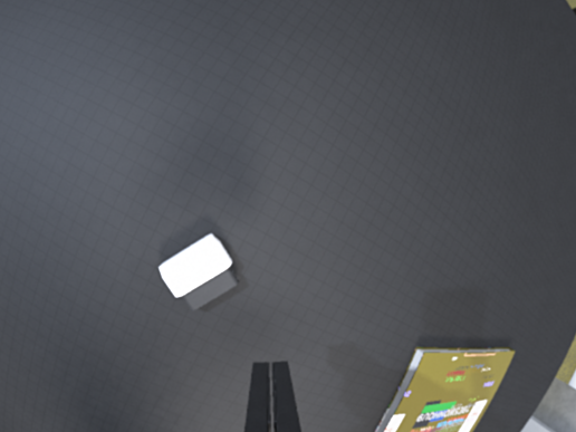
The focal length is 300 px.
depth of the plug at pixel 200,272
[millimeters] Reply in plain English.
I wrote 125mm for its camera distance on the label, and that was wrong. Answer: The range from the camera to the plug at pixel 200,272 is 152mm.
